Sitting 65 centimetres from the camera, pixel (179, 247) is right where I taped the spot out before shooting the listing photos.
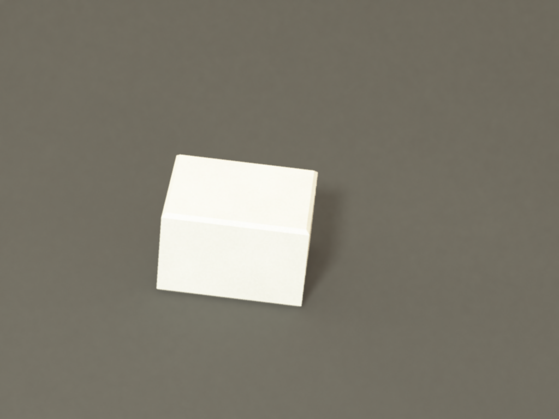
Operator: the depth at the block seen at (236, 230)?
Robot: 64.5 centimetres
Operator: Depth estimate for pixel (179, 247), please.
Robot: 65 centimetres
